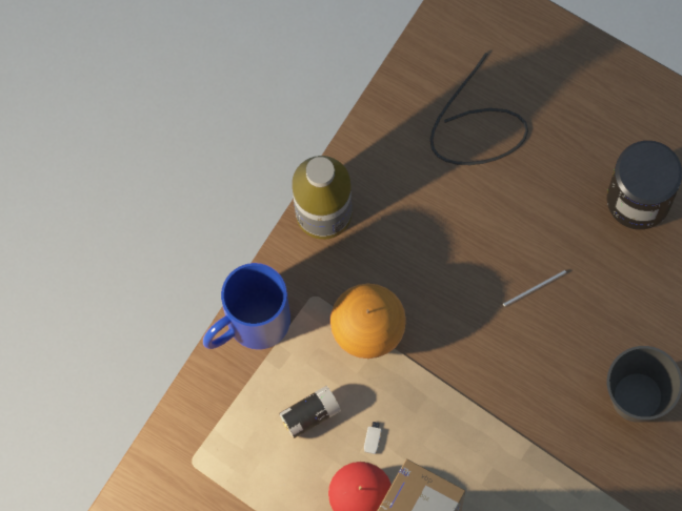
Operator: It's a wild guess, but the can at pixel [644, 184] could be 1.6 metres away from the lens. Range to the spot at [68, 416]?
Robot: 3.24 metres
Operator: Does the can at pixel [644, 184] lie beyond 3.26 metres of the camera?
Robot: No
